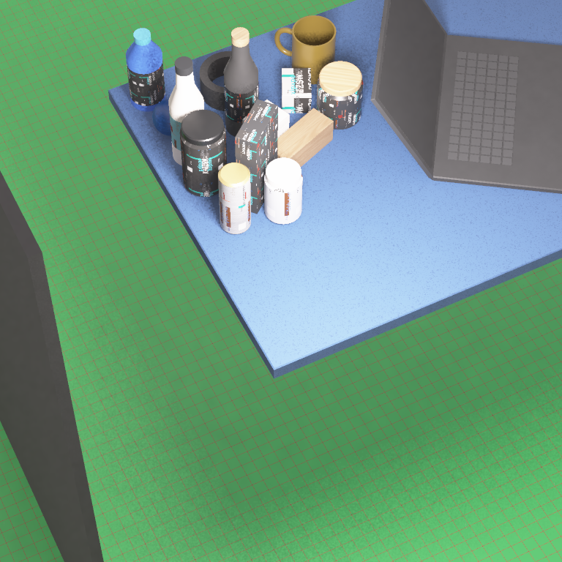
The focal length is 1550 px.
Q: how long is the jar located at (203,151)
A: 16 cm
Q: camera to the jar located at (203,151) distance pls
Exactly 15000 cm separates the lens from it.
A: Roughly 259 cm. The 15000 cm figure must have the wrong number or unit.
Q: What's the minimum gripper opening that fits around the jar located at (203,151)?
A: 8 cm
